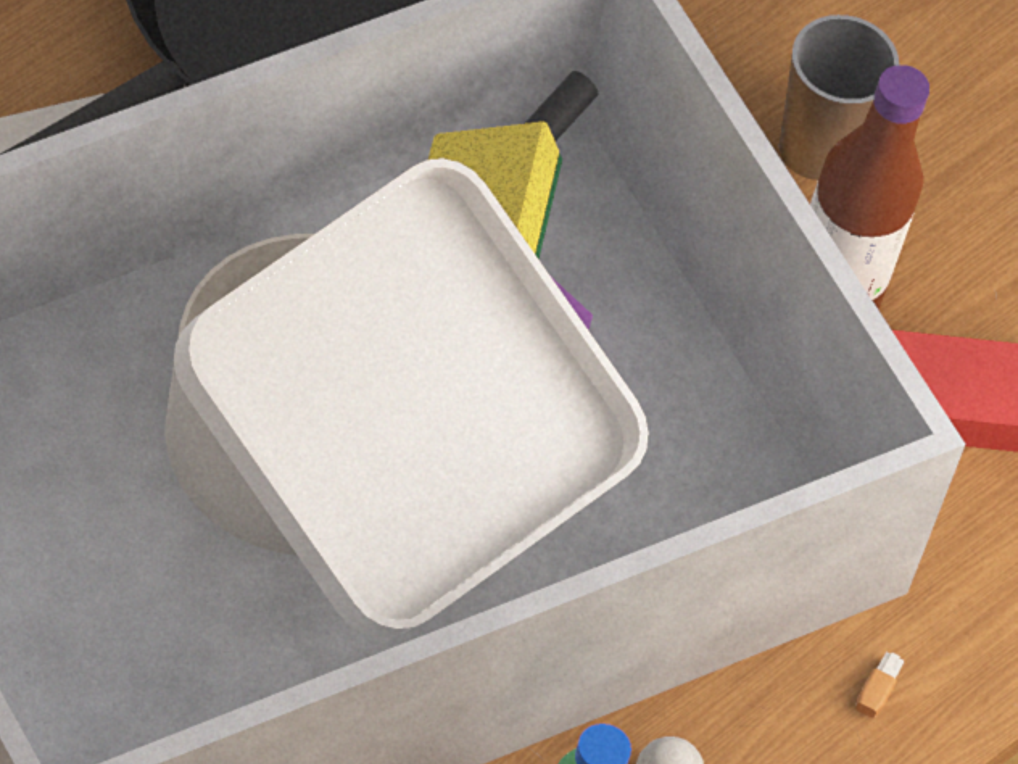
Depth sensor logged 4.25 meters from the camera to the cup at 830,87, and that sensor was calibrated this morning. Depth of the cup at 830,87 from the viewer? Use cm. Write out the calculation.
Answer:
Depth = 425.0 cm, as given
There's nothing to calculate: the depth is 425.0 cm.
